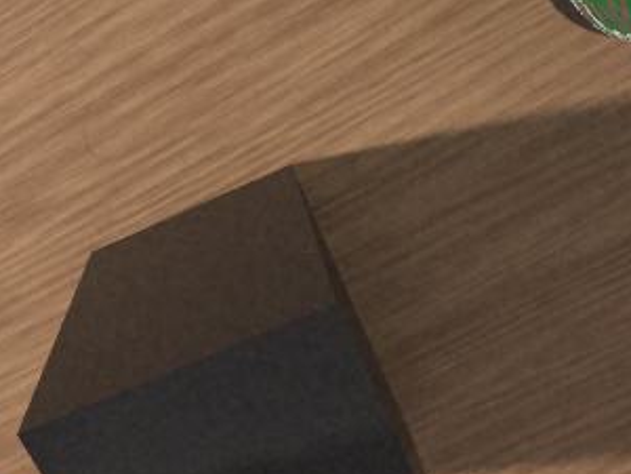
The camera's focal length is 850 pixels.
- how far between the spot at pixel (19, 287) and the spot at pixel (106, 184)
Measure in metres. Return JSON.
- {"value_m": 0.037}
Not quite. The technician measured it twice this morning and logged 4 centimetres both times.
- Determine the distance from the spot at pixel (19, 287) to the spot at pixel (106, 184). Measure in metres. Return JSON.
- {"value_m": 0.04}
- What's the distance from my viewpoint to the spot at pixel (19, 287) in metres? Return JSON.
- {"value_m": 0.233}
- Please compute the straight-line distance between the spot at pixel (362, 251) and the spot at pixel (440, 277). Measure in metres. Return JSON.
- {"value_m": 0.024}
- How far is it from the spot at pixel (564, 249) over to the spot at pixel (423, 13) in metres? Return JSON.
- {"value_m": 0.078}
